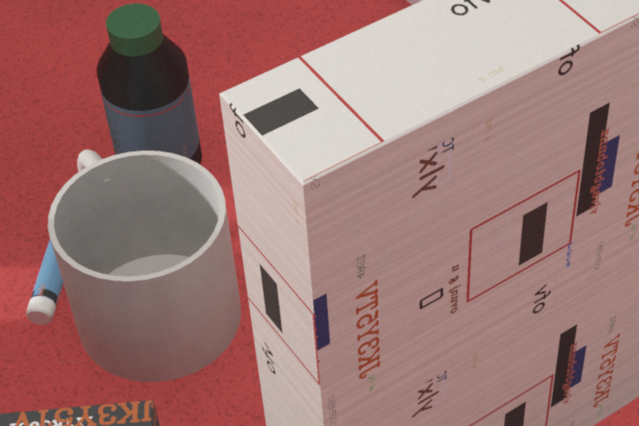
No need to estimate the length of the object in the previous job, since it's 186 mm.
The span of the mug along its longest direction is 124 mm.
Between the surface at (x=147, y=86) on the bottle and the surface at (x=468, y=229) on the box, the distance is 317 mm.
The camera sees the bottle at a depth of 795 mm.
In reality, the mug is 87 mm wide.
